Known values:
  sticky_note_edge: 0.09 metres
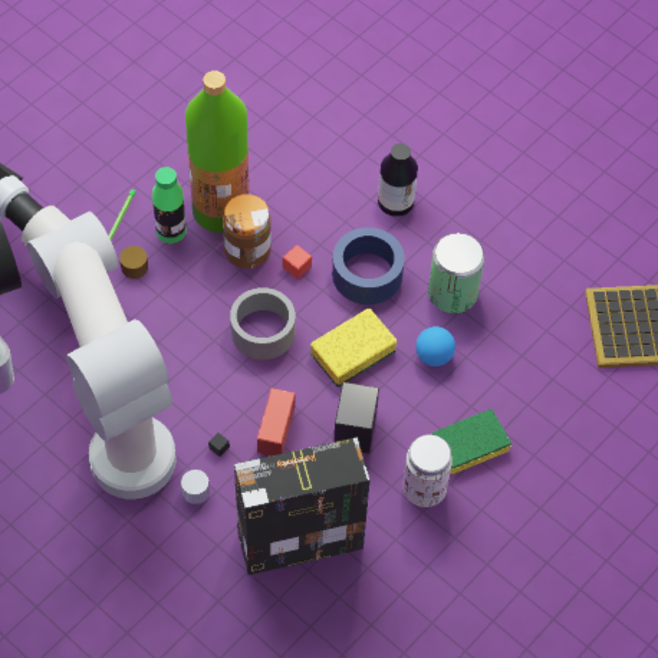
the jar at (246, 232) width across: 0.07 metres
